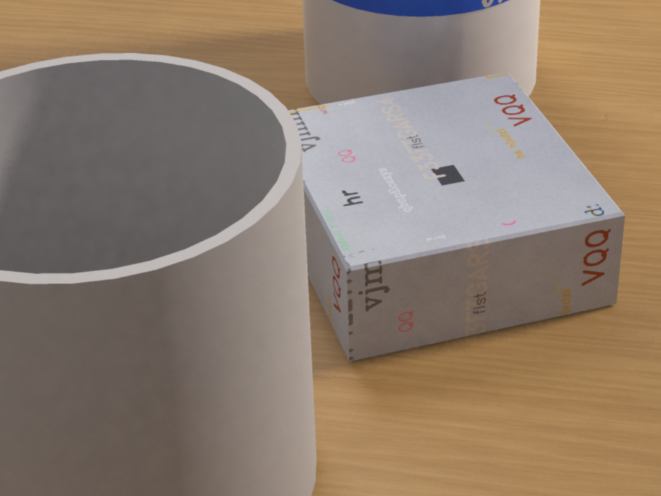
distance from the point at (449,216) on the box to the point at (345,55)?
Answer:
10.1 centimetres
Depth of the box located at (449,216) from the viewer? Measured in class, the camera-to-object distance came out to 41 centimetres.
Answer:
41 centimetres
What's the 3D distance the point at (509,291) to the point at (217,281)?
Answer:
13.1 centimetres
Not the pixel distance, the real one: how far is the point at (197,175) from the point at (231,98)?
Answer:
2.8 centimetres
